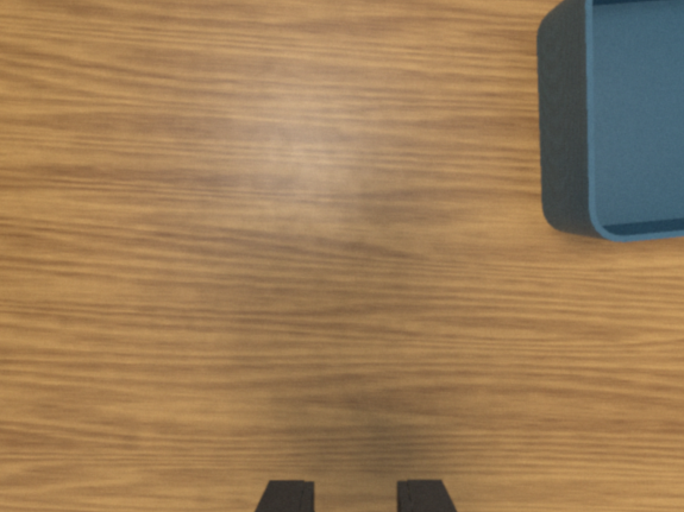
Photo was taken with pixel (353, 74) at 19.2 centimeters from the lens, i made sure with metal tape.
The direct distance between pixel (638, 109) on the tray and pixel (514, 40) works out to 5.6 centimeters.
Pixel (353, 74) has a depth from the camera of 19.2 centimeters.
